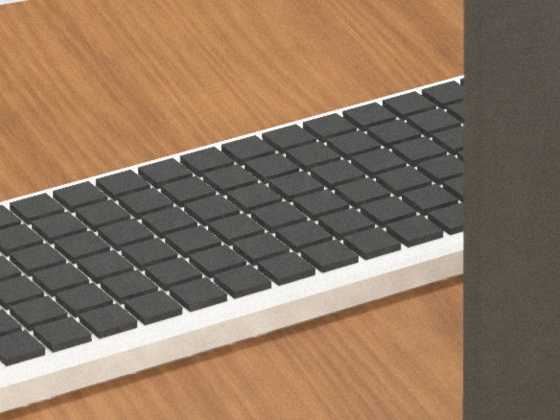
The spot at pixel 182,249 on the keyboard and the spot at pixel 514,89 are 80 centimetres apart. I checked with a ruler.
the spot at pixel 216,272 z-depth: 183.9 centimetres
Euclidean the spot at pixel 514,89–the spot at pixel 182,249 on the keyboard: 80 centimetres
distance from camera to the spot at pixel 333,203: 189.8 centimetres
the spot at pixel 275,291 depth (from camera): 182.5 centimetres
